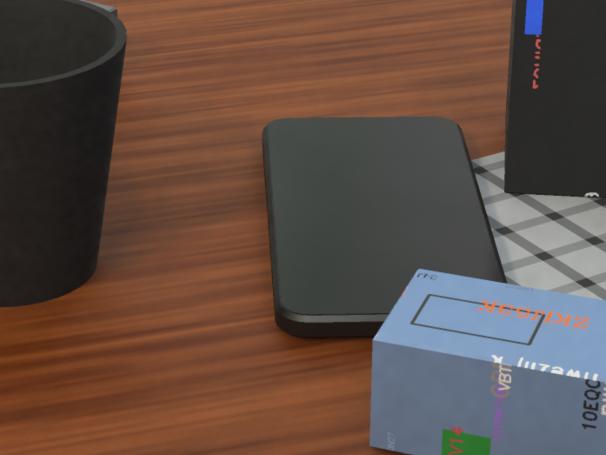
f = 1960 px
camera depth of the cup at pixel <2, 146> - 58.7 centimeters.
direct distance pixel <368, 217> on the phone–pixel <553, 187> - 7.5 centimeters.
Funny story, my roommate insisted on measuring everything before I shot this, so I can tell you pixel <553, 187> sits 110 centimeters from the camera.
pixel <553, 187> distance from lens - 110 centimeters.
